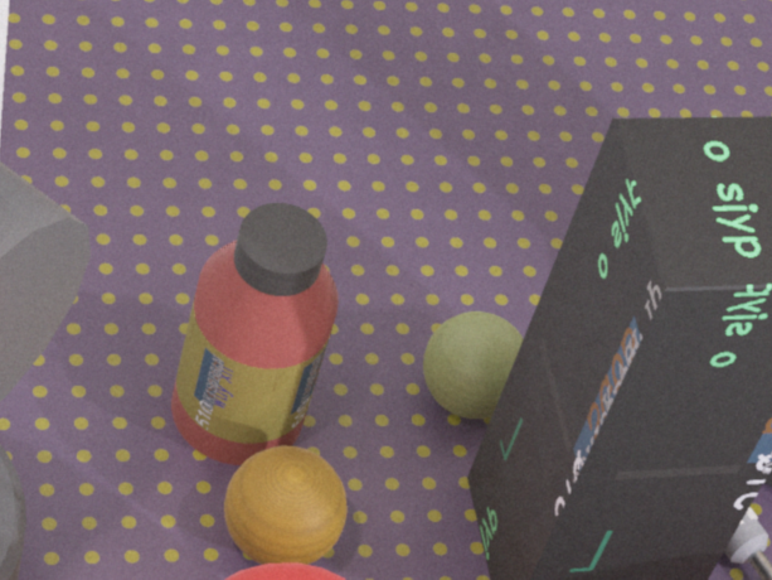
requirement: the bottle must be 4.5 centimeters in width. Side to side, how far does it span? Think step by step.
Distance from the camera ≈ 88.8 cm
Edge pixels: (190, 316), (325, 350)
Apparent span = √((325 - 190)² + (350 - 316)²) = 139 px
Focal length ≈ 2570 px
Real span = distance from the camera · apparent span / focal length = 88.8 · 139 / 2570 = 4.8 cm
